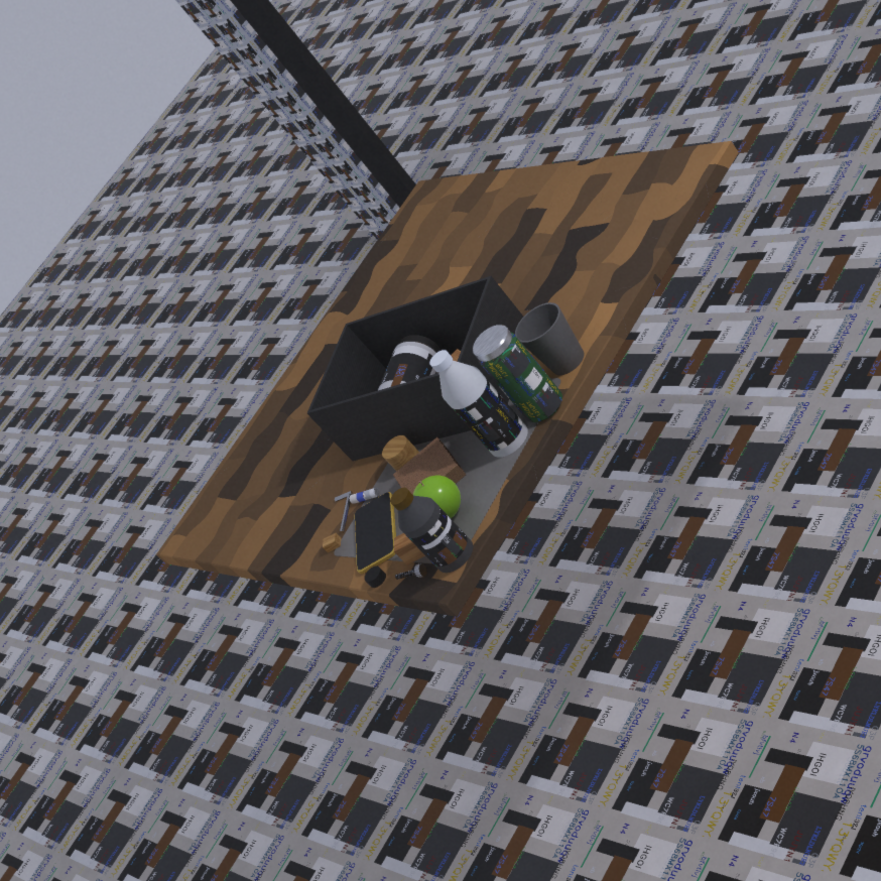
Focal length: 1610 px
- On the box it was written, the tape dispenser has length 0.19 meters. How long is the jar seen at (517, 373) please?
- Along its longest axis, the jar seen at (517, 373) measures 0.16 meters.
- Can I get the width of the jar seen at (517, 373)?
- The width of the jar seen at (517, 373) is 0.06 meters.
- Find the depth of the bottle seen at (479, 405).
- The bottle seen at (479, 405) is at a depth of 2.29 meters.
